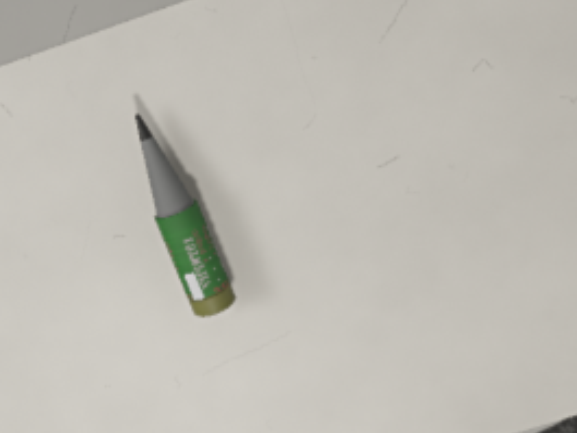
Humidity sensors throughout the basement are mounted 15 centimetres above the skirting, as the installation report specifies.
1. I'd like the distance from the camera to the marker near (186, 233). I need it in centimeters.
about 37.9 centimetres
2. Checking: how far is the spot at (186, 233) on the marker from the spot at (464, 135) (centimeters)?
about 12.1 centimetres
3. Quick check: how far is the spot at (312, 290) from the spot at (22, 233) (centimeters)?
about 12.5 centimetres
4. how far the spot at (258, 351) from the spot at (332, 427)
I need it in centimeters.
about 4.9 centimetres
